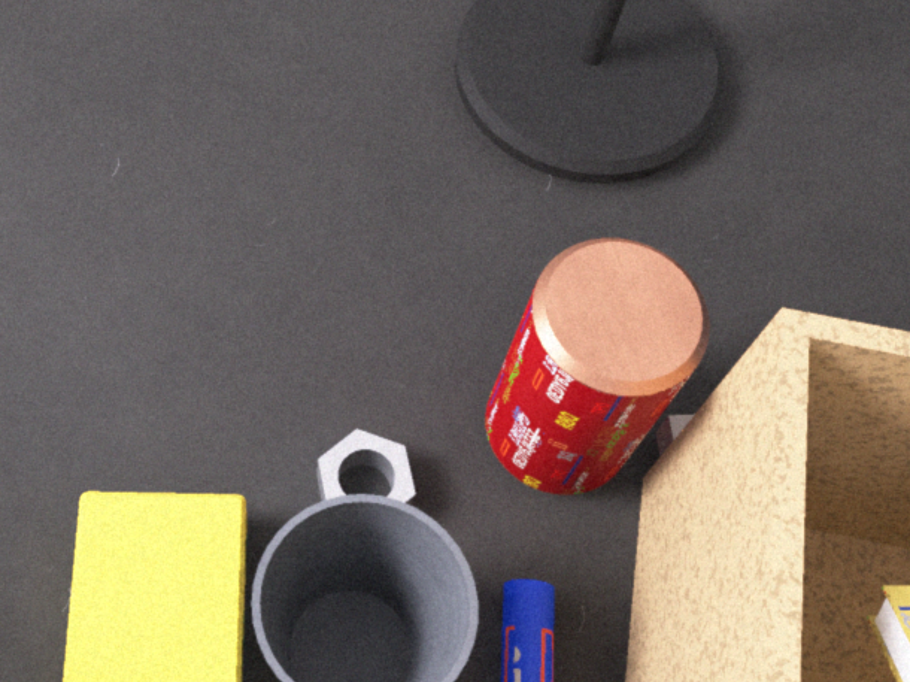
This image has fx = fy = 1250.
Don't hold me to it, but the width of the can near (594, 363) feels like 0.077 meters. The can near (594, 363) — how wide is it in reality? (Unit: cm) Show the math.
Depth ≈ 47.0 cm
Edges: (524, 315), (659, 417)
Span in the image = sqrt((659 - 524)^2 + (417 - 315)^2) = 169 px
True span = depth * span in the image / focal length = 47.0 * 169 / 1250 = 6.4 cm
